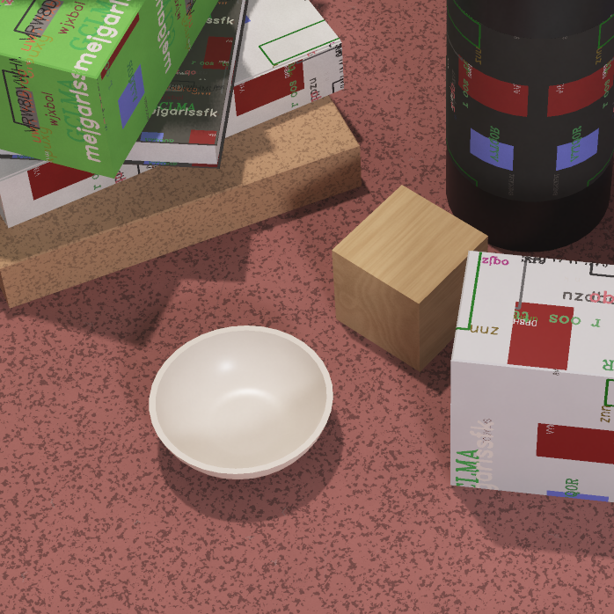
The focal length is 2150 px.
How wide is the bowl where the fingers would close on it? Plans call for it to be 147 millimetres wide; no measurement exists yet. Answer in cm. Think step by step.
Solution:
Depth: about 102.4 cm
Edges: (149, 402), (332, 402)
Apparent size = 332 - 149 = 183 px
Actual size = depth * apparent size / focal length = 102.4 * 183 / 2150 = 8.7 cm
